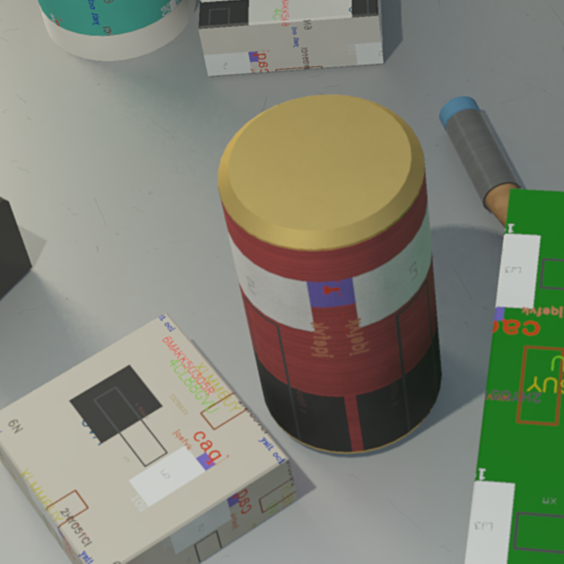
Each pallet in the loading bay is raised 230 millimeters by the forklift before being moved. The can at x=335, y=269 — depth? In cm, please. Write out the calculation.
True span ≈ 6.4 cm
Edge pixels: (238, 282), (432, 266)
Span in pixels = √((432 − 238)² + (282 − 266)²) = 195 px
Focal length ≈ 1770 px
Distance from the camera = focal length × true span / span in pixels = 1770 × 6.4 / 195 = 58.1 cm
